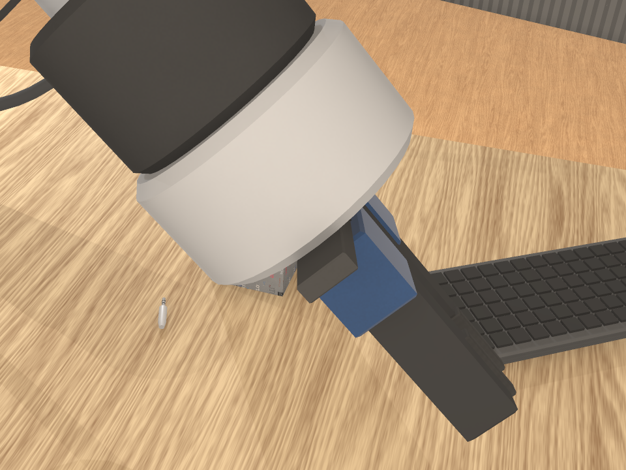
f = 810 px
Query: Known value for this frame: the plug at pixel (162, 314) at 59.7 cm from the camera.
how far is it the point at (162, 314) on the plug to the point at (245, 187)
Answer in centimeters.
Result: 44.9 cm
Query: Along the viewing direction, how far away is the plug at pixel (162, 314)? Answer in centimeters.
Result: 59.7 cm
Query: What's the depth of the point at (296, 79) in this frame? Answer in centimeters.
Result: 16.2 cm
